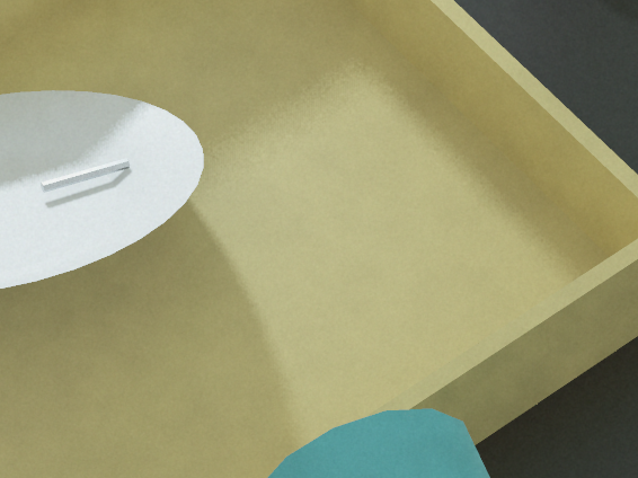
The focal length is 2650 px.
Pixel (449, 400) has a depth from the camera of 134 cm.
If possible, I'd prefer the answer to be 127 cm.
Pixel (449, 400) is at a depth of 134 cm.
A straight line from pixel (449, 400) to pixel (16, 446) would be 23 cm long.
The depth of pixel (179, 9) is 158 cm.
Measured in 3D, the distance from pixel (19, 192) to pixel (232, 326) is 14 cm.
